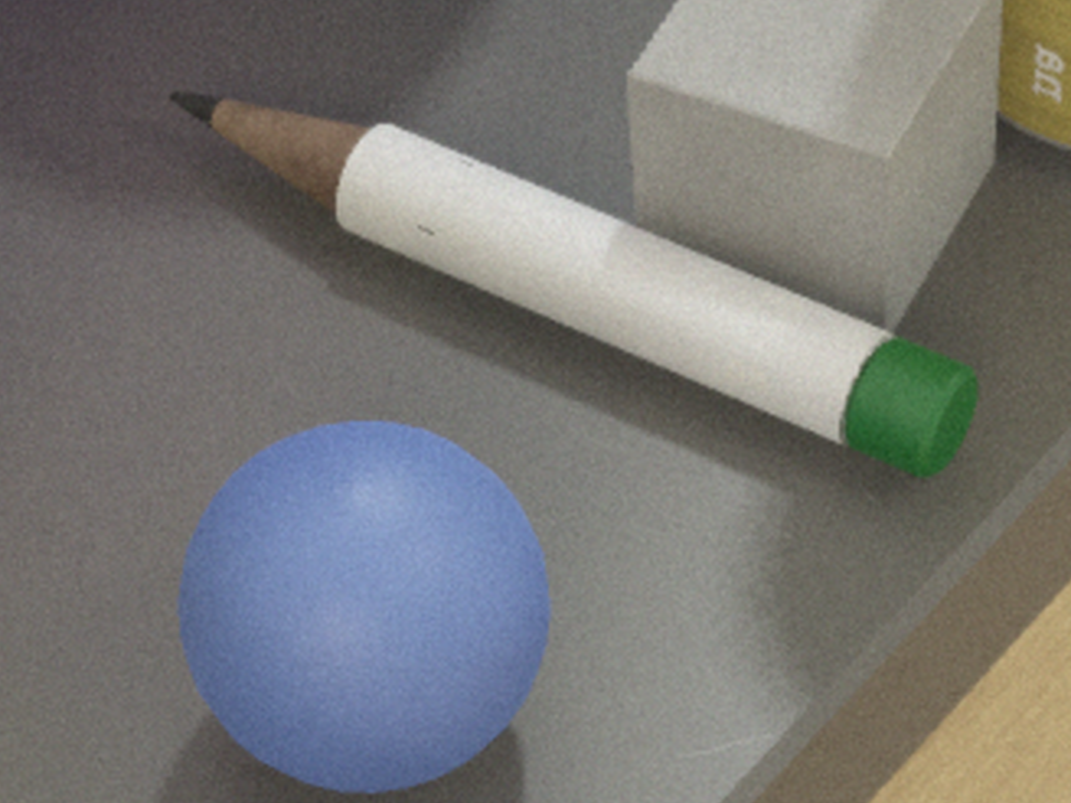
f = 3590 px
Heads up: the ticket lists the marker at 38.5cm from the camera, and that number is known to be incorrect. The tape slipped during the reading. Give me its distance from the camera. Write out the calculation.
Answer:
Physical size ≈ 1.3 cm
Endpoints: (547, 314), (592, 209)
Size in the image = √((592 - 547)² + (314 - 209)²) = 114 px
Distance = focal length × physical size / size in the image = 3590 × 1.3 / 114 = 40.9 cm
